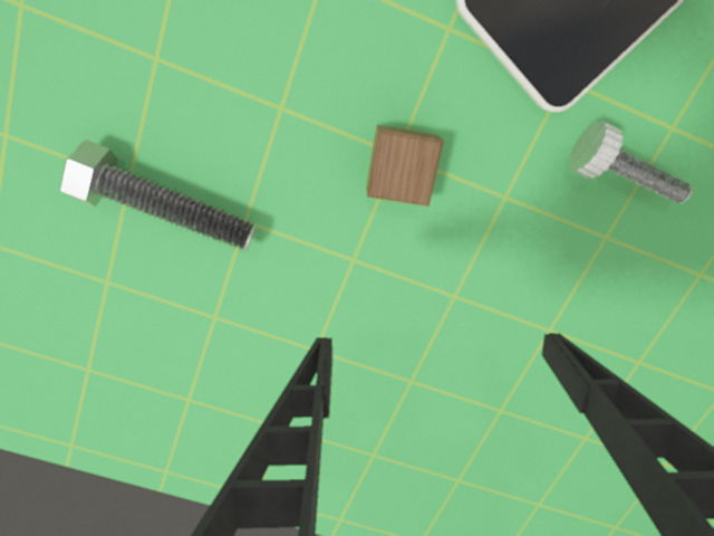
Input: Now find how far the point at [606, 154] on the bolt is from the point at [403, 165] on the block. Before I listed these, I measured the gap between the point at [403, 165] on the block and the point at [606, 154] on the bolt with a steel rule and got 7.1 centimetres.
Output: 7.1 centimetres
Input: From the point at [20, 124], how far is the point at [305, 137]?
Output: 10.7 centimetres
